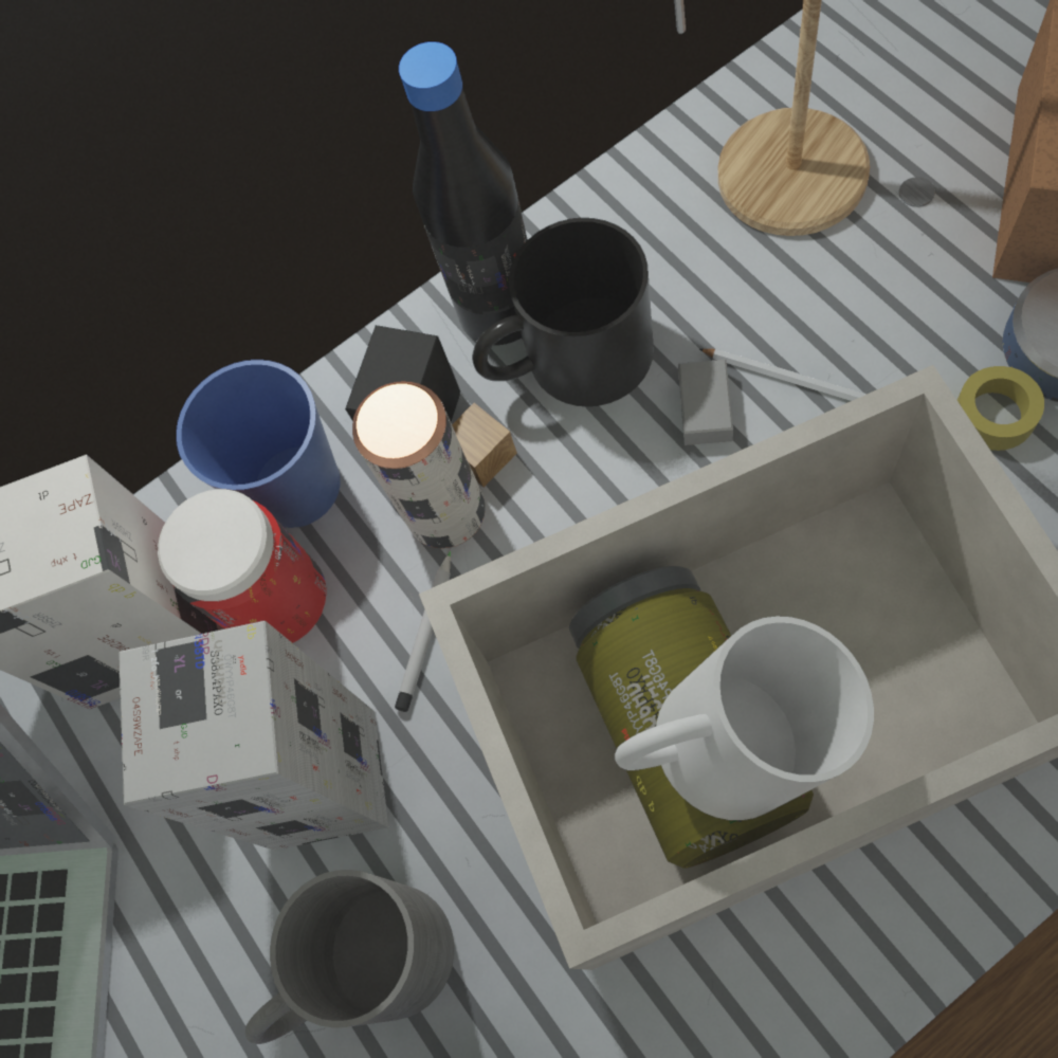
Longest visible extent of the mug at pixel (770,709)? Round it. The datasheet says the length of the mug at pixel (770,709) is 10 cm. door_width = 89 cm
10 cm.
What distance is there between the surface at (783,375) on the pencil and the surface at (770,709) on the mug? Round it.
24 cm.
